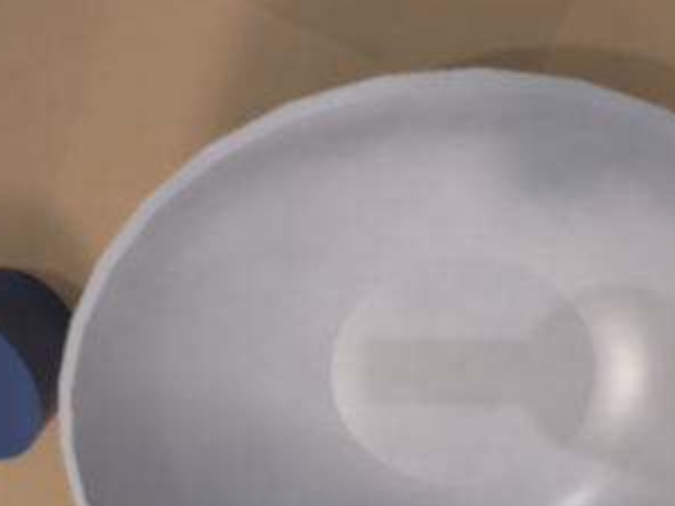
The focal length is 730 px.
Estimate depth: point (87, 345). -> roughly 14.9 centimetres
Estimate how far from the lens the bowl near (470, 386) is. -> roughly 20.4 centimetres
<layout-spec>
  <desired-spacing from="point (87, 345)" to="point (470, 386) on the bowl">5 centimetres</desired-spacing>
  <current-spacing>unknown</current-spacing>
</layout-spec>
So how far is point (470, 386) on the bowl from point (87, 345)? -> roughly 10.9 centimetres
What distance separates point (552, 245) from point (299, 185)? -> roughly 6.8 centimetres
